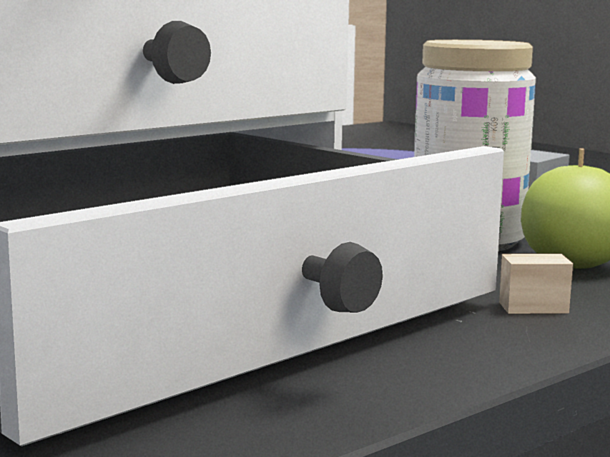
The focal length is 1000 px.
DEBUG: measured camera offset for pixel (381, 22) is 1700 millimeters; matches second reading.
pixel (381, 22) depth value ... 1700 millimeters
